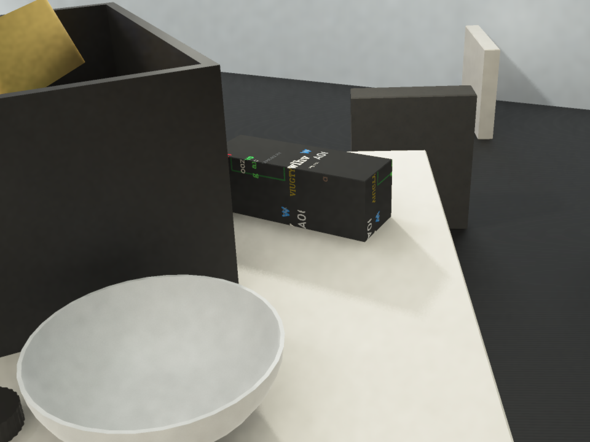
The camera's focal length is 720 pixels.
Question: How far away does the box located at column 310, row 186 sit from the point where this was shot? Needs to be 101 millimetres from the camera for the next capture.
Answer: About 776 millimetres

